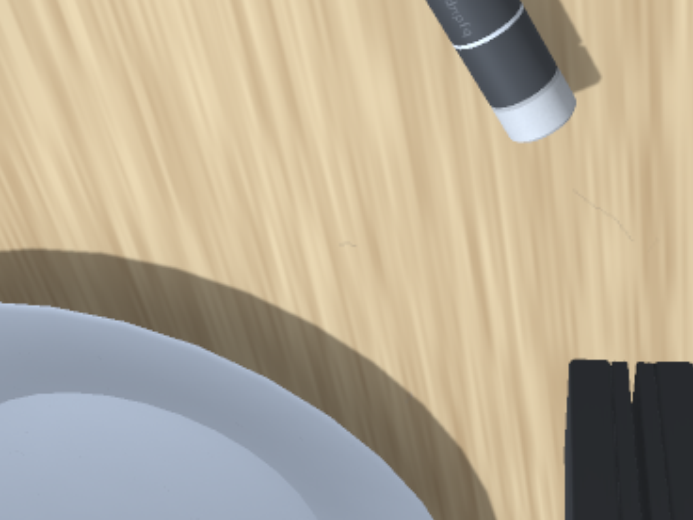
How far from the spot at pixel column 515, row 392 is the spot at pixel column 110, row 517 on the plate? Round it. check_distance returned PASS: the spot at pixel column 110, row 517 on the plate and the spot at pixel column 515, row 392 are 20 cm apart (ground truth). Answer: 20 cm
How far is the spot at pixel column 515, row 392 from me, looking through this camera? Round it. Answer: 41 cm
